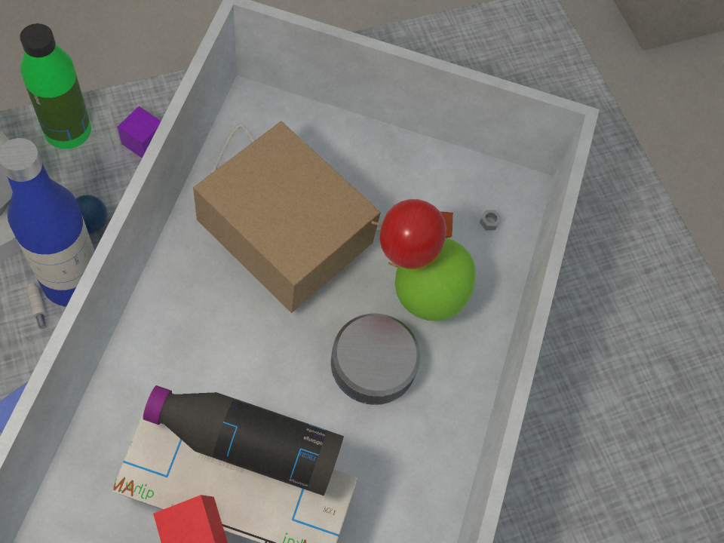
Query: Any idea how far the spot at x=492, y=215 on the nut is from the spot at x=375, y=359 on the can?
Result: 8.9 inches
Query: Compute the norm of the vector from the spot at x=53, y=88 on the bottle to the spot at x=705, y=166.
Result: 63.2 inches
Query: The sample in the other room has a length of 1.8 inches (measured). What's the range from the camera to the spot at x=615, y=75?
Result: 86.5 inches
